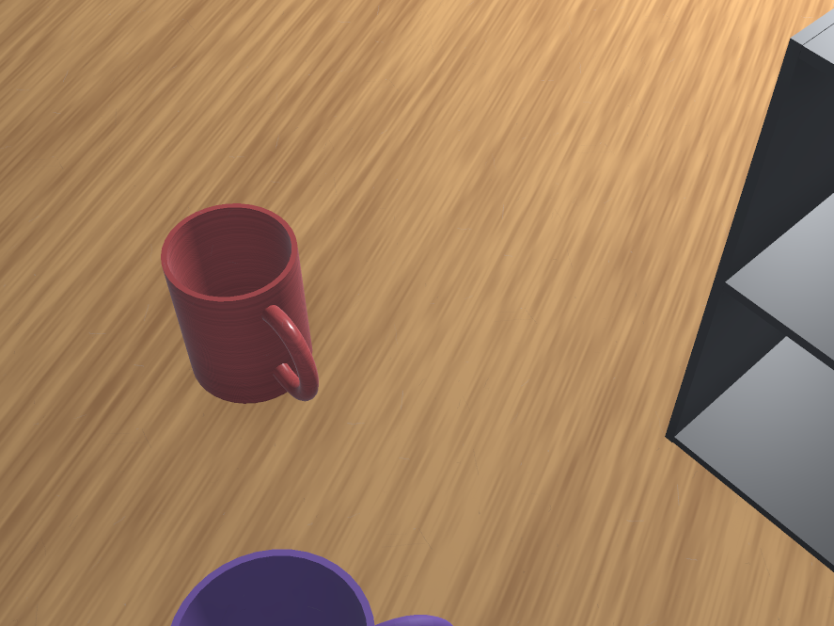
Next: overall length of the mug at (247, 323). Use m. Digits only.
0.11

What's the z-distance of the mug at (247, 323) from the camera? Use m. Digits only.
0.556

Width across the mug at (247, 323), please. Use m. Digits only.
0.065

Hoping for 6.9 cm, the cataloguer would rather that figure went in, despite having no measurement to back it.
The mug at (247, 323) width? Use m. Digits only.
0.065

